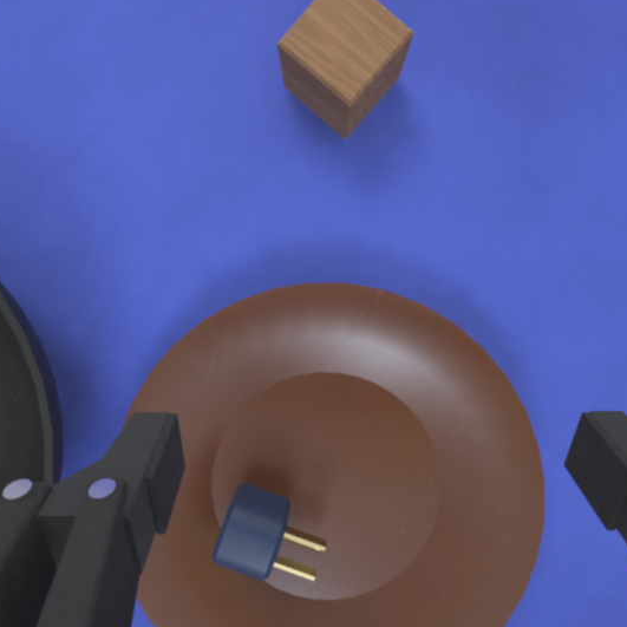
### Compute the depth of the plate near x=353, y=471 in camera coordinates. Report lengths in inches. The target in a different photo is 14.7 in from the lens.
8.3

